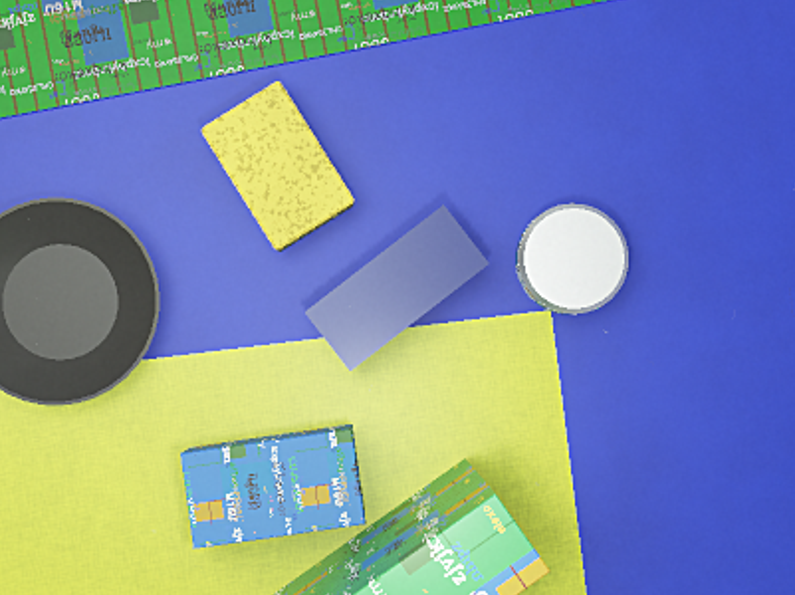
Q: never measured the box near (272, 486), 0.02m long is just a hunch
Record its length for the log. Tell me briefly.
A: About 0.13m, I think.
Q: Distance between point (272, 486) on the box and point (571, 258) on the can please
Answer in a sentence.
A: They're about 0.29m apart.
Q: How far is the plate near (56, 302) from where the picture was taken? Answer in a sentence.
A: It's roughly 1.28m from the lens.
